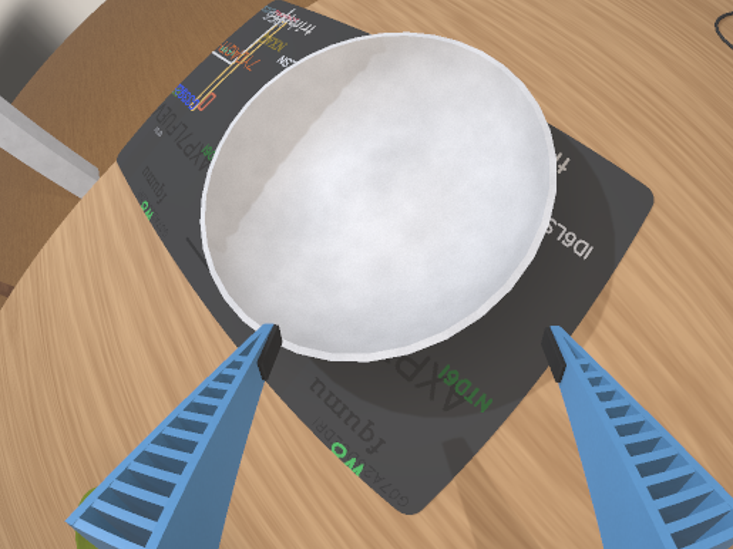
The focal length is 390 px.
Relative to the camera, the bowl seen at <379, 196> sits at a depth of 198 millimetres.
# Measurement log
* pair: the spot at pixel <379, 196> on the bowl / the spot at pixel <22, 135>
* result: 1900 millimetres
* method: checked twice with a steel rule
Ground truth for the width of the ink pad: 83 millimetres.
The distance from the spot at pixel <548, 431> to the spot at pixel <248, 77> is 291 millimetres.
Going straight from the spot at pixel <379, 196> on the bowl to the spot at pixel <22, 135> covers 1900 millimetres.
